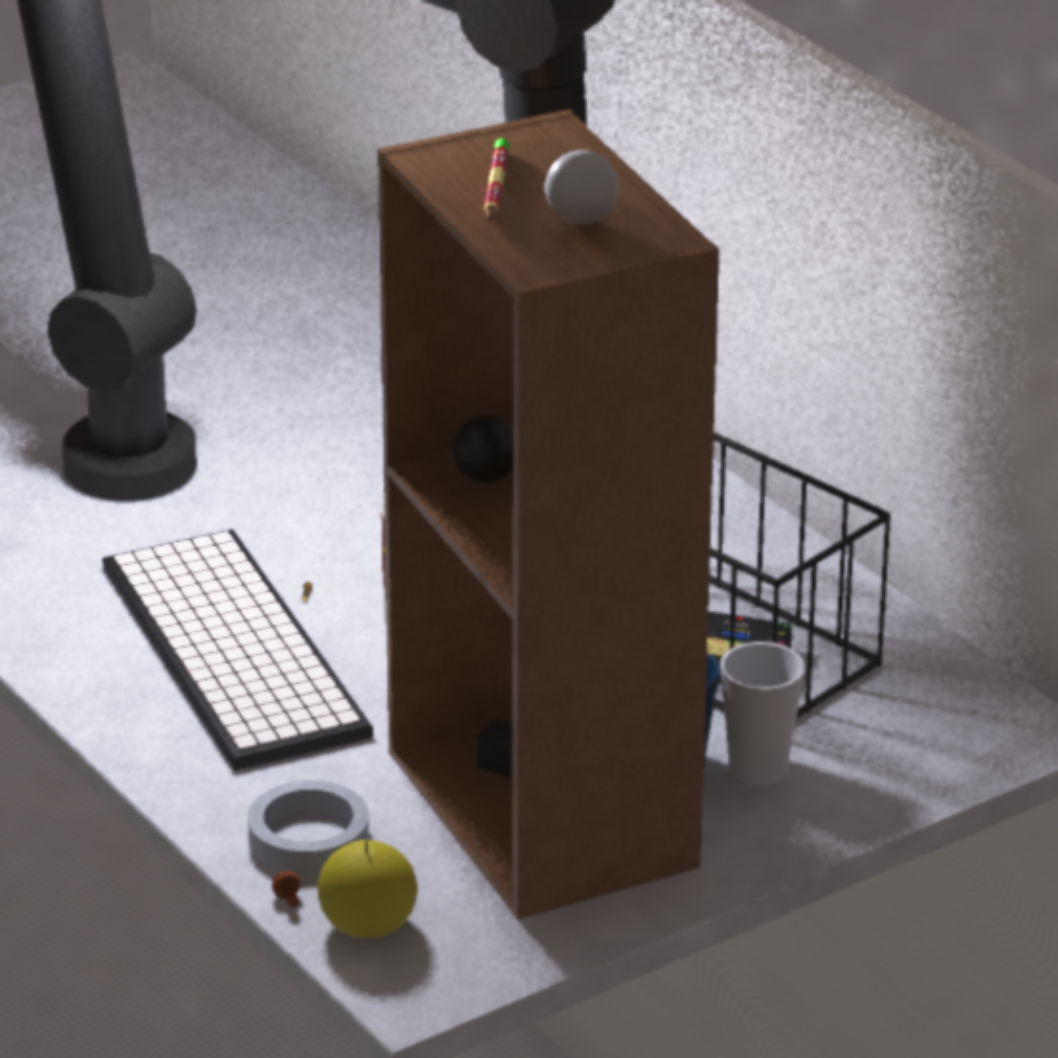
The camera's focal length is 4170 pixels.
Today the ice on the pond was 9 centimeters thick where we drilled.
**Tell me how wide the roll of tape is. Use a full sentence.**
The width of the roll of tape is 10 centimeters.

